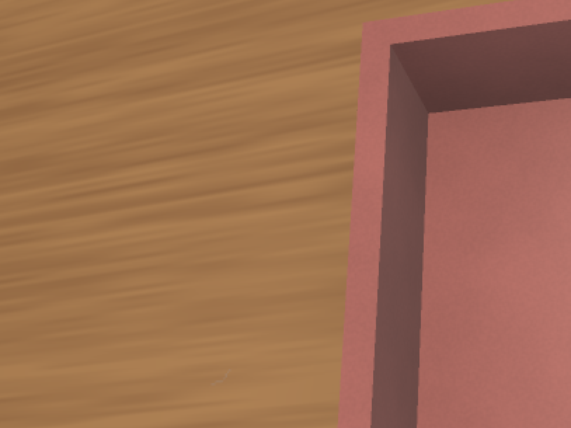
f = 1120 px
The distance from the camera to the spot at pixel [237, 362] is 10.9 inches.
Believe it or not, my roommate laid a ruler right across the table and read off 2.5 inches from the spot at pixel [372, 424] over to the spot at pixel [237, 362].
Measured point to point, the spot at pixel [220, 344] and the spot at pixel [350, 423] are 2.6 inches apart.
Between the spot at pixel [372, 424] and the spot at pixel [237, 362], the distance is 2.5 inches.
